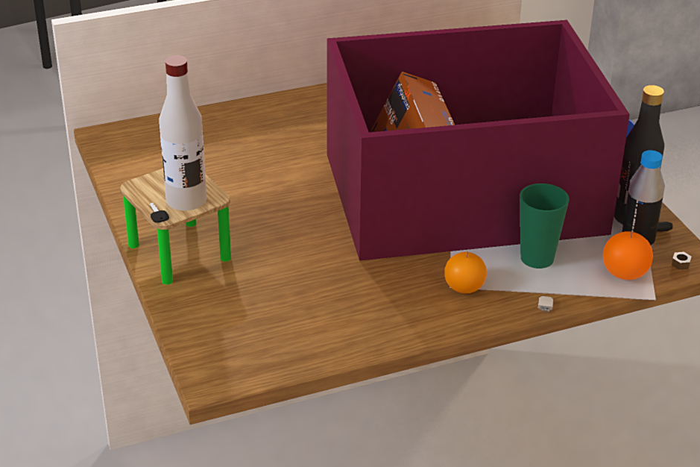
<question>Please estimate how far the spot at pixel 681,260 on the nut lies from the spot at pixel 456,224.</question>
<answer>0.34 m.</answer>
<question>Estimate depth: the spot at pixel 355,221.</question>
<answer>2.05 m.</answer>
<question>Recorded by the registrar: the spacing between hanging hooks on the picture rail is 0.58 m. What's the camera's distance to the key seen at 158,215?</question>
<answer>1.95 m.</answer>
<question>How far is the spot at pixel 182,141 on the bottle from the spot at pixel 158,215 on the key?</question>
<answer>0.12 m.</answer>
